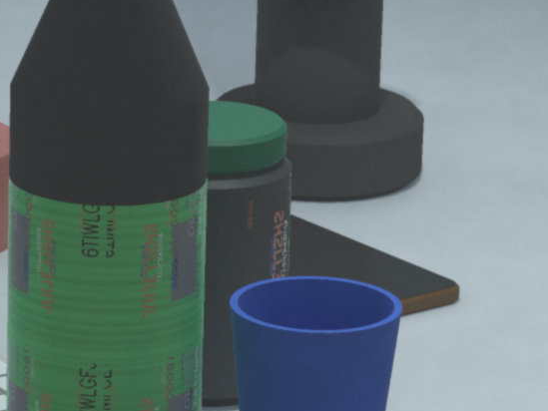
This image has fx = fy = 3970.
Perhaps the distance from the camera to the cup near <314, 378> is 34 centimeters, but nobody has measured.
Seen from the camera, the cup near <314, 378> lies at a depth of 154 centimeters.
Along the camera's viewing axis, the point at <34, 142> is 149 centimeters out.
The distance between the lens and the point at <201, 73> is 151 centimeters.
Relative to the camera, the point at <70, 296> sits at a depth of 150 centimeters.
